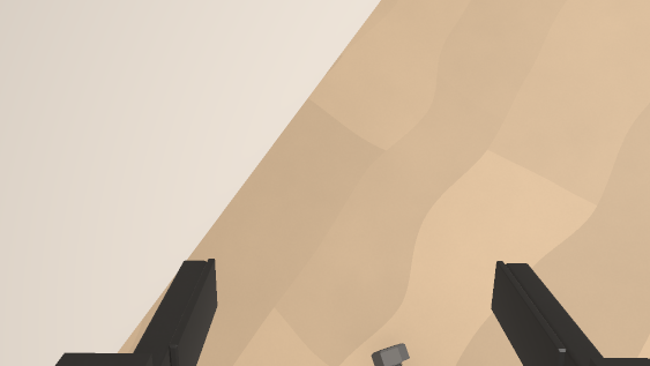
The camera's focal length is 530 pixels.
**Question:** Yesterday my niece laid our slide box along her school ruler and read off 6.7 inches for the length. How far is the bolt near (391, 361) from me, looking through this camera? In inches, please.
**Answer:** About 8.2 inches.

